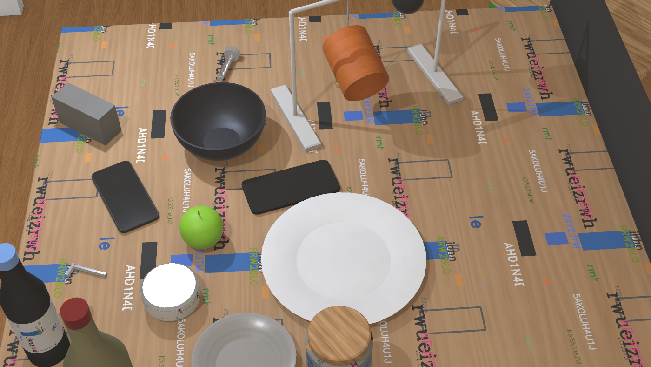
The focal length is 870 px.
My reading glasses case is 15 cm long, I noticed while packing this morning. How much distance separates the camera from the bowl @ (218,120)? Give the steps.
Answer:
Real size ≈ 15.8 cm
Edge pixels: (170, 121), (264, 121)
Size in pixels = 264 − 170 = 94 px
Distance = focal length × real size / size in pixels = 870 × 15.8 / 94 = 146.2 cm
